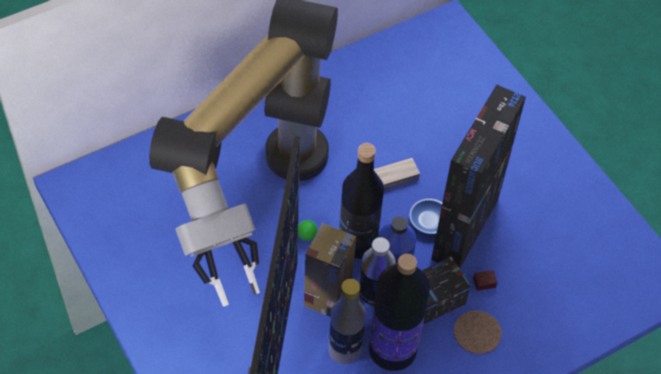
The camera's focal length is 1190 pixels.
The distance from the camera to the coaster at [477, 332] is 2.19 m.
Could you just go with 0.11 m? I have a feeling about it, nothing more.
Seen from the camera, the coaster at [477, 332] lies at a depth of 2.19 m.
